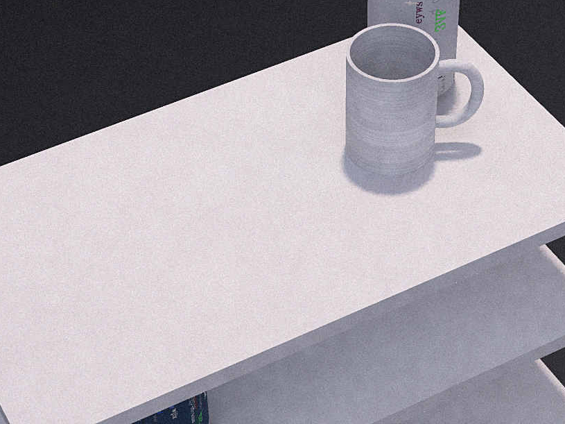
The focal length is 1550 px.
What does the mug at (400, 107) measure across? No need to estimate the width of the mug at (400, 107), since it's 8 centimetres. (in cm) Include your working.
Real size = 8.0 cm (as stated)
So the width is 8.0 cm.
